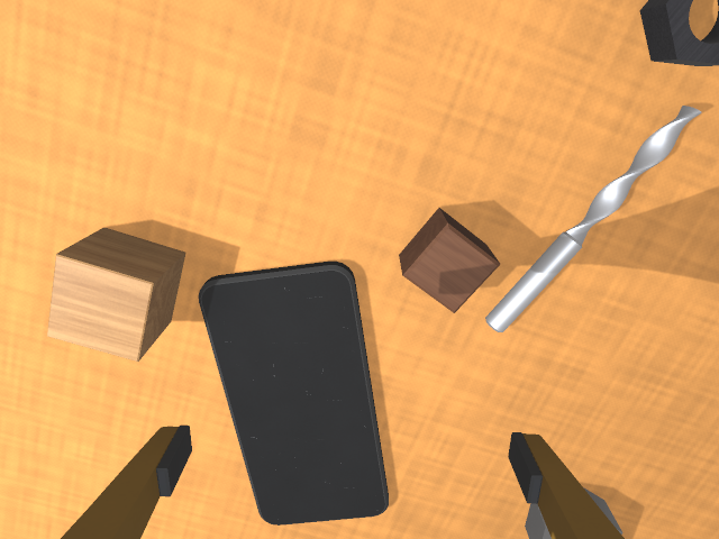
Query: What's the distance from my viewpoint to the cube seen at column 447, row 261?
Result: 0.186 meters.
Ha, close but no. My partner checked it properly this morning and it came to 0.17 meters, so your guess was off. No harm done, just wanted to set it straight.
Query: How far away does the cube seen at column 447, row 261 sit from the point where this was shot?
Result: 0.17 meters.
